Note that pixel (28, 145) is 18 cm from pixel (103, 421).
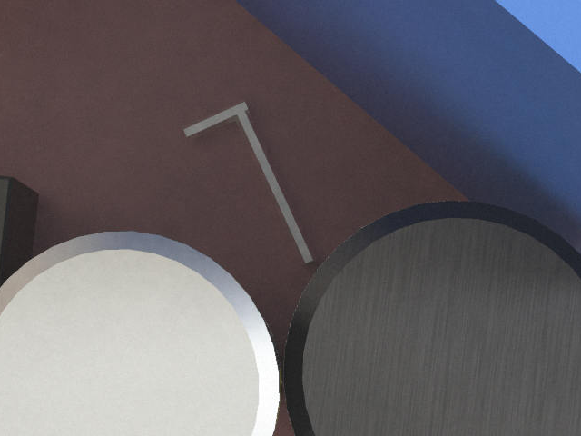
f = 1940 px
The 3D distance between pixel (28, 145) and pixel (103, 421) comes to 18 cm.
